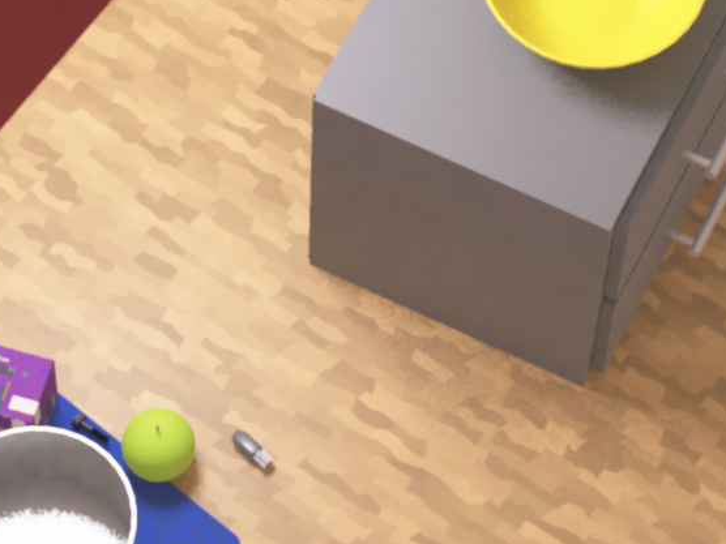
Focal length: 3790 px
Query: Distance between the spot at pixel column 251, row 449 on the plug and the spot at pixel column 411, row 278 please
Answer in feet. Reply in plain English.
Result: The straight-line distance between the spot at pixel column 251, row 449 on the plug and the spot at pixel column 411, row 278 is 0.7 feet.
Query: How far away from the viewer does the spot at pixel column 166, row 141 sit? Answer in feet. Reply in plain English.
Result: The range from the camera to the spot at pixel column 166, row 141 is 11.3 feet.
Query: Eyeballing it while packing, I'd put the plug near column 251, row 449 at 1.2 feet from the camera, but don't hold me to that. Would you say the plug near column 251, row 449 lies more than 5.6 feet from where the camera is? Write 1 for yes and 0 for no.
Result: 1
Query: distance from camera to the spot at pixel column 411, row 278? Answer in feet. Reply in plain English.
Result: Measured from the camera, the spot at pixel column 411, row 278 is 10.9 feet away.
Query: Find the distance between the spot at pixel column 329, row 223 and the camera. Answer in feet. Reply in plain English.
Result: The camera is separated from the spot at pixel column 329, row 223 by 10.8 feet.
